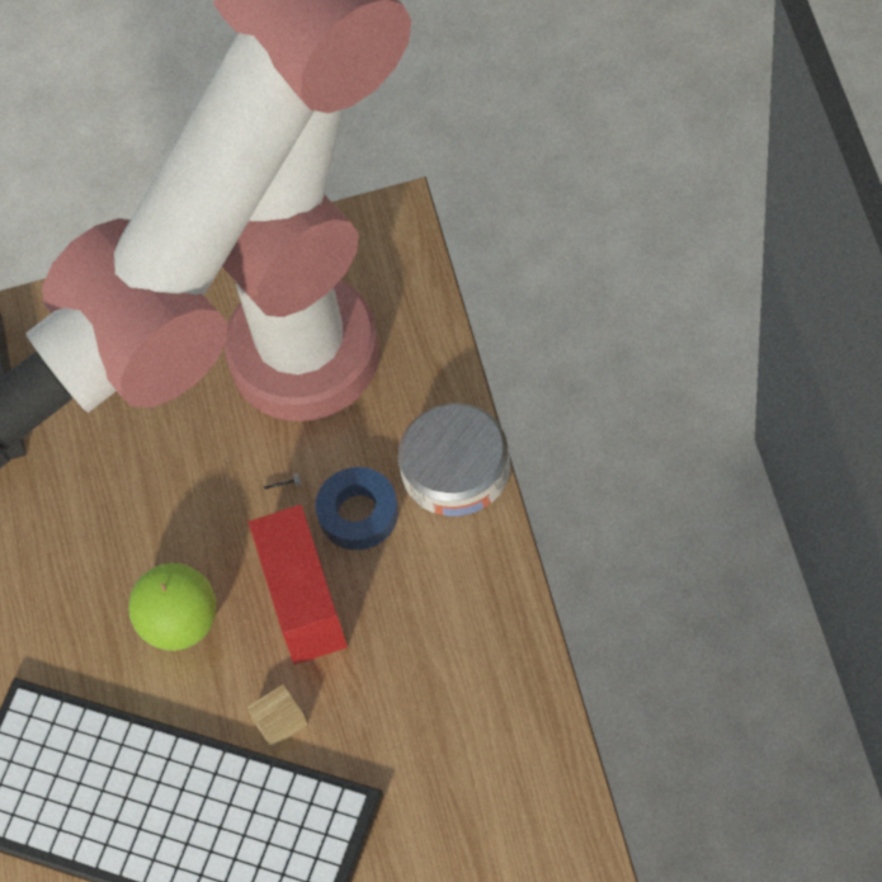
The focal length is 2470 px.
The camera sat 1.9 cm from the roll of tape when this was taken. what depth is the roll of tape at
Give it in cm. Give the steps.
1.9 cm can't be right, so I'll go by the picture.
Physical size ≈ 6.2 cm
Opposite edges: (318, 521), (394, 496)
Apparent size = √((394 − 318)² + (521 − 496)²) = 80 px
Depth = focal length × physical size / apparent size = 2470 × 6.2 / 80 = 191.4 cm
